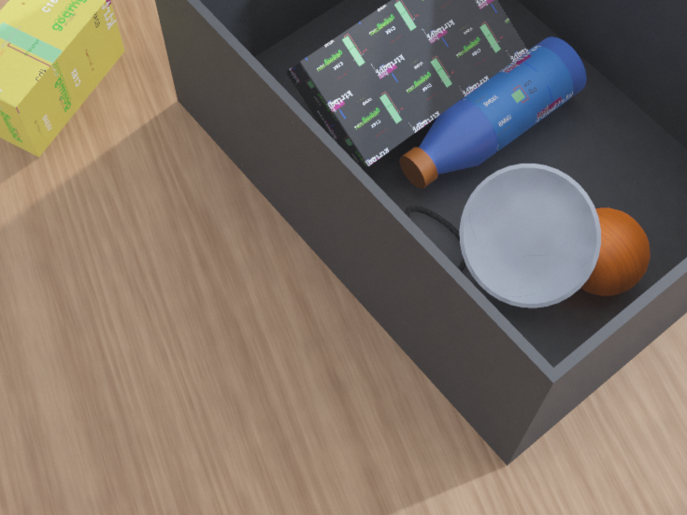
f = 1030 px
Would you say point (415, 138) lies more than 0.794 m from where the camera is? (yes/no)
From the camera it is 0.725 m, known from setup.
No.
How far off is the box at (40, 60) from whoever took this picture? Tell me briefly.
The box at (40, 60) has a depth from the camera of 0.68 m.
